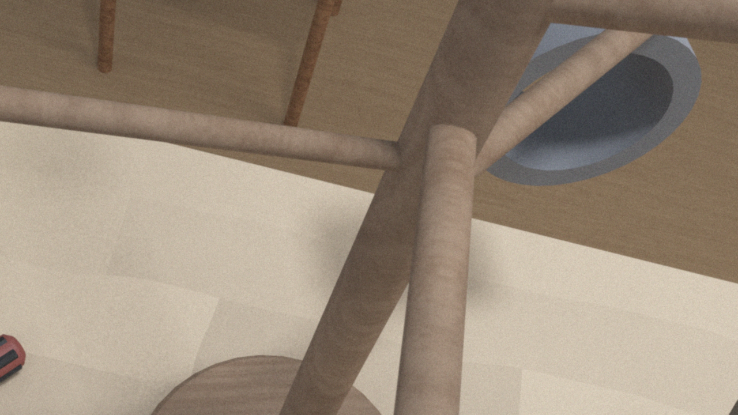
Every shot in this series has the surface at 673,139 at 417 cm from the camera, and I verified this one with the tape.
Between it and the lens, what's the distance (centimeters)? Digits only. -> 417
